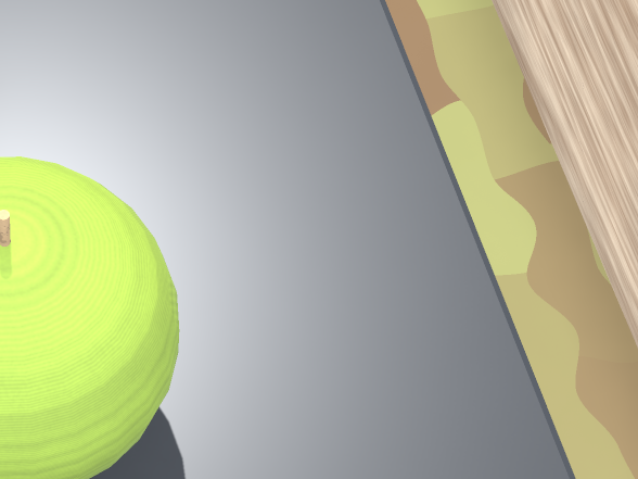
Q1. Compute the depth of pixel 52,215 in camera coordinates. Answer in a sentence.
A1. Its depth is about 67 cm.

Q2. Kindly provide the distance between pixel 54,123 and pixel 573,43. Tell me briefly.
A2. Roughly 110 cm.

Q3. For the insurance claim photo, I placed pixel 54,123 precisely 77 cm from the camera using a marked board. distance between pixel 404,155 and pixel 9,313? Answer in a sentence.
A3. It comes to 14 cm.

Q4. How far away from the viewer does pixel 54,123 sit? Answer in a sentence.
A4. The stated value is 77 cm.

